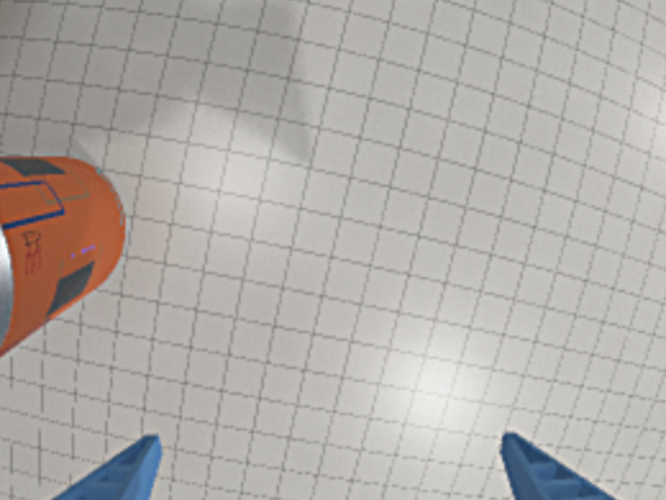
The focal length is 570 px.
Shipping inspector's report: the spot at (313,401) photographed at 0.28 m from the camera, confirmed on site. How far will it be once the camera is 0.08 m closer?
0.2 m
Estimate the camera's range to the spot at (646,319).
Approx. 0.29 m
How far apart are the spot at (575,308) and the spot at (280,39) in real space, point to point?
Approx. 0.203 m
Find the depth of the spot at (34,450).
Approx. 0.271 m
